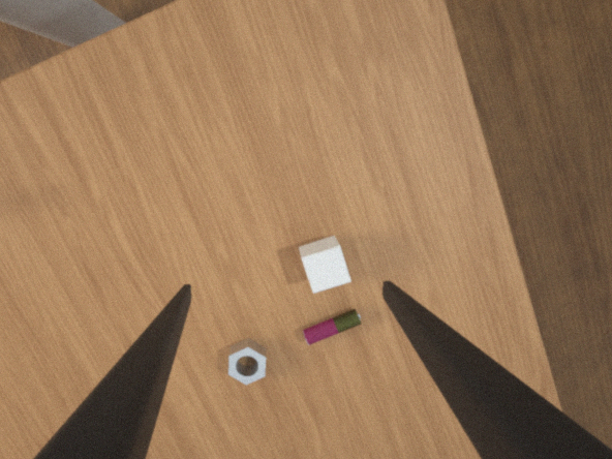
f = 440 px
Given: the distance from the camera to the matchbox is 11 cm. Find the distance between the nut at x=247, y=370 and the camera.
39.5 cm.
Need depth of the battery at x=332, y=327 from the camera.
38.5 cm.
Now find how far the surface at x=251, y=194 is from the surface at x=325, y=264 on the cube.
8.3 cm.
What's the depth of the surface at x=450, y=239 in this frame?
38.9 cm.
